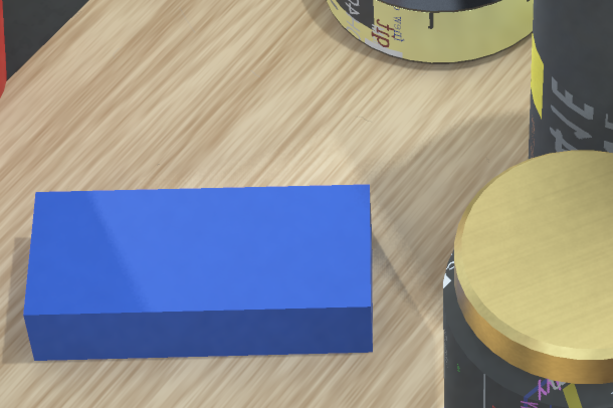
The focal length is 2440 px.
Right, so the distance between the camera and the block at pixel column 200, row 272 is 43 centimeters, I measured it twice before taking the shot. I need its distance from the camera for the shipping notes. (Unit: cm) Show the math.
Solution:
Distance ≈ 43.0 cm (given)
Answer: 43.0 cm
